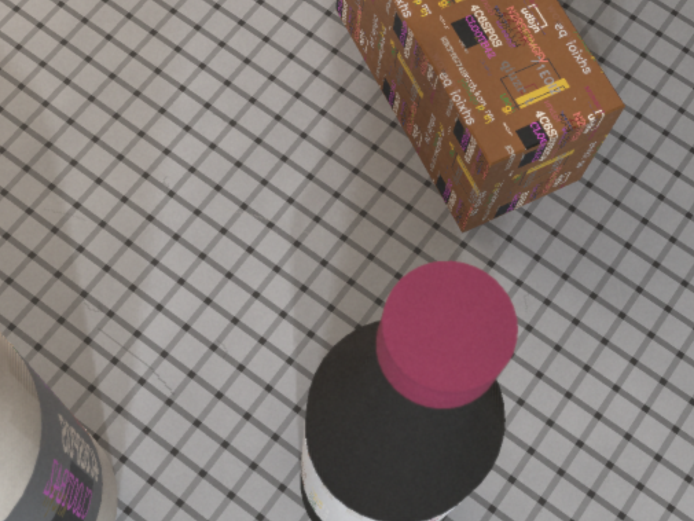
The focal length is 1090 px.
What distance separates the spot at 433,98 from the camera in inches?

18 in

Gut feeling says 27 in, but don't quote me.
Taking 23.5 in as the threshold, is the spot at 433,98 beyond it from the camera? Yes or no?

no

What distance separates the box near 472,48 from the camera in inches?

17.5 in

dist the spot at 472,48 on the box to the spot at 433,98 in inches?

1 in

